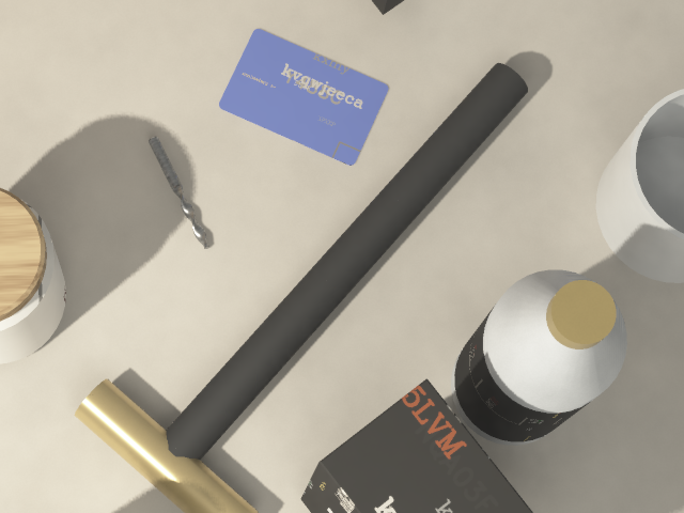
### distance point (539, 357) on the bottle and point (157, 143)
11 inches

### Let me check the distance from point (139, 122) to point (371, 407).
8 inches

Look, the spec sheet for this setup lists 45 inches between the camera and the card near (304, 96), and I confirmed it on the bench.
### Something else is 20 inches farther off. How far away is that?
65 inches

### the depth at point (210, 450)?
43 inches

